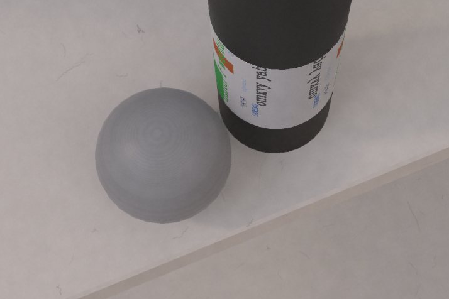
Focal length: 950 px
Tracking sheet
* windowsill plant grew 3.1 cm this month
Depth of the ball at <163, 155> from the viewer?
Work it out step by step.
Actual span: about 6.4 cm
Opposite edges: (95, 162), (230, 148)
Span in pixels = sqrt((230 - 95)^2 + (162 - 148)^2) = 136 px
Depth = focal length * actual span / span in pixels = 950 * 6.4 / 136 = 44.7 cm
